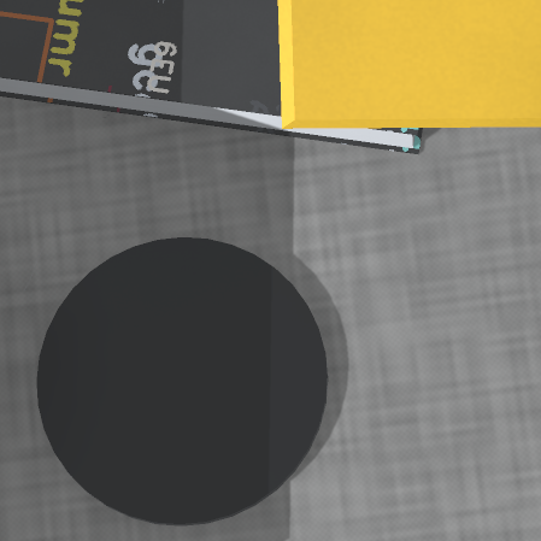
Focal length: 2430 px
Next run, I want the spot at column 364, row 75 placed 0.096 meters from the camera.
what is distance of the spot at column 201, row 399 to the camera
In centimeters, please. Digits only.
77

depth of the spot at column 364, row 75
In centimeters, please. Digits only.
34

